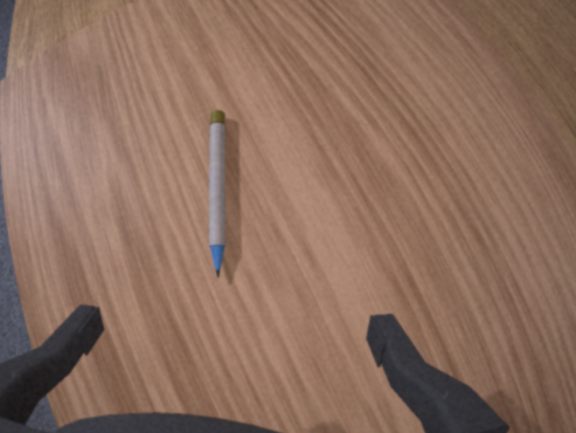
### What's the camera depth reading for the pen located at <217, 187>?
around 189 mm

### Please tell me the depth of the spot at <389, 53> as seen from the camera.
around 228 mm

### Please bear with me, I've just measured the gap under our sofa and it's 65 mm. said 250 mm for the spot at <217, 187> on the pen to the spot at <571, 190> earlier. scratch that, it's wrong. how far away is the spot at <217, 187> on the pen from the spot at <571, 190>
around 251 mm

